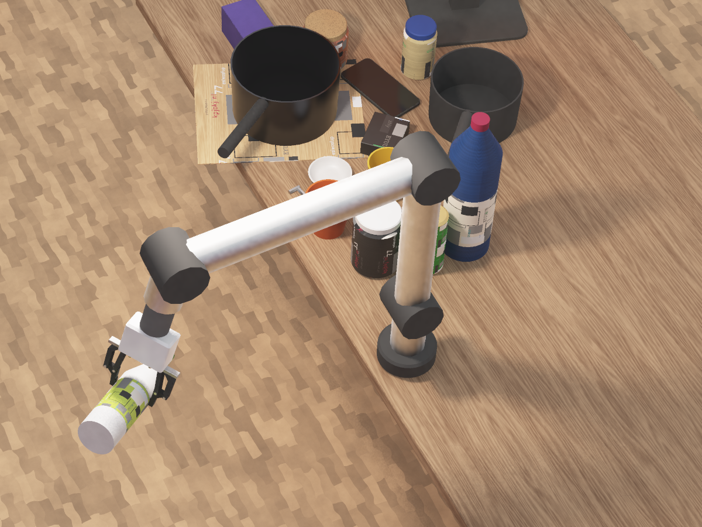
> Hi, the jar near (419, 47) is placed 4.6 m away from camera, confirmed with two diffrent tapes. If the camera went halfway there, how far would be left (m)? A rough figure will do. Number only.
2.3
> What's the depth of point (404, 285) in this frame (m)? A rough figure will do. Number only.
3.9
